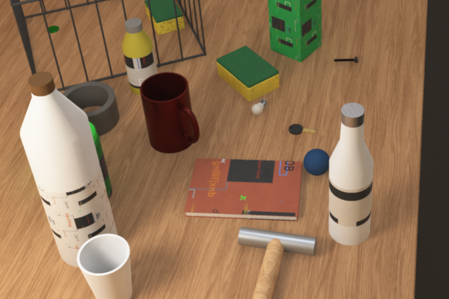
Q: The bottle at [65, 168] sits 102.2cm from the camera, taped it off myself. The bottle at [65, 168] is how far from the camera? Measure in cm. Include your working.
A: Depth ≈ 102.2 cm (your figure)
No estimate is needed, so the answer is 102.2 cm.
